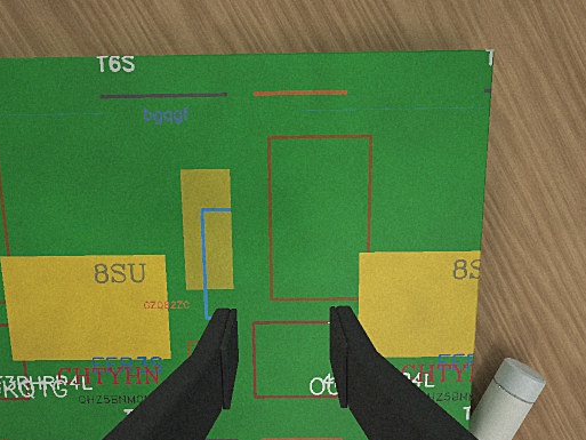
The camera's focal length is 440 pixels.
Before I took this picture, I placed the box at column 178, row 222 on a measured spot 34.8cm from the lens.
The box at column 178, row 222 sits 34.8cm from the camera.
